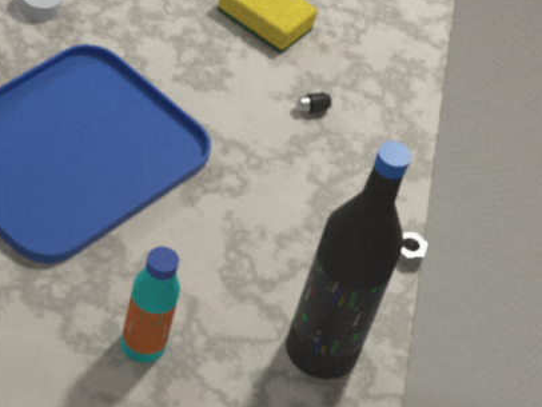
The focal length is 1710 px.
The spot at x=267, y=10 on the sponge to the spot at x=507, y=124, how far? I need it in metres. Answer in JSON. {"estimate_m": 1.14}
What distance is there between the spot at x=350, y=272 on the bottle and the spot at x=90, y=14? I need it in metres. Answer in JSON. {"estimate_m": 0.57}
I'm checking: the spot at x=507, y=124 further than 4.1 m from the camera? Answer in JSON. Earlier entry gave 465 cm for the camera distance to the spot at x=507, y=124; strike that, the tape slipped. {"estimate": false}
